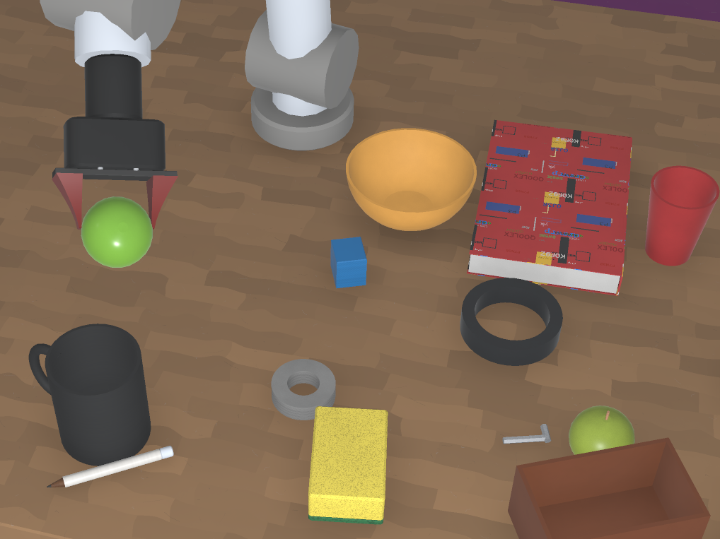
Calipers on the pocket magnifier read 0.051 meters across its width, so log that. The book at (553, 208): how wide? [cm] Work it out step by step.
Depth ≈ 143.0 cm
Endpoints: (480, 195), (626, 216)
Apparent size = √((626 − 480)² + (216 − 195)²) = 148 px
Focal length ≈ 1300 px
Physical size = depth × apparent size / focal length = 143.0 × 148 / 1300 = 16.3 cm
